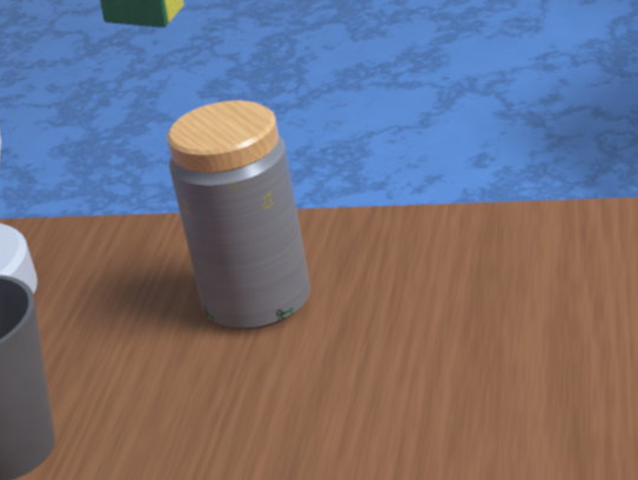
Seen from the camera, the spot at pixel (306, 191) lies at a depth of 222.6 centimeters.
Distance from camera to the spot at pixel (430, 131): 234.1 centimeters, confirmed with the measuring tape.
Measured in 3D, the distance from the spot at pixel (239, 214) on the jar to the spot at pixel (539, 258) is 19.7 centimeters.
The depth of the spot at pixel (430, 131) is 234.1 centimeters.
